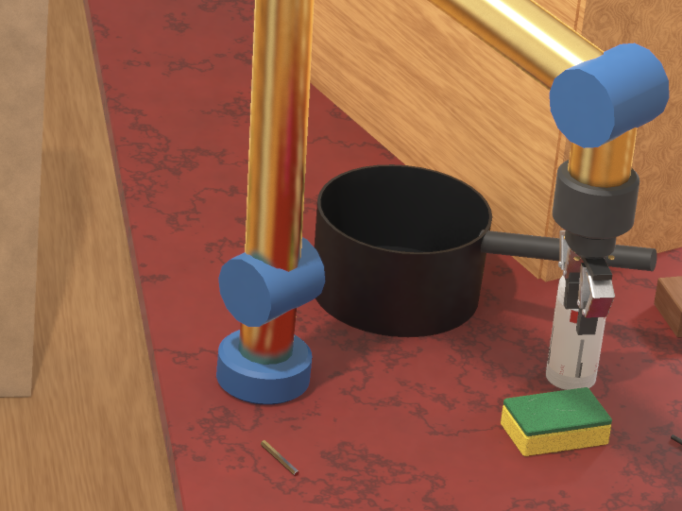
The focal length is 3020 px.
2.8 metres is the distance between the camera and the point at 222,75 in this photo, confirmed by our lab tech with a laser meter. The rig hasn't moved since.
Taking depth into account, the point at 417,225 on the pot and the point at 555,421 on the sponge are 0.3 metres apart.
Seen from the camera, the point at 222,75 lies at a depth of 2.8 metres.
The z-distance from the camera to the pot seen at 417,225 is 2.5 metres.
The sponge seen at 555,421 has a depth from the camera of 2.3 metres.
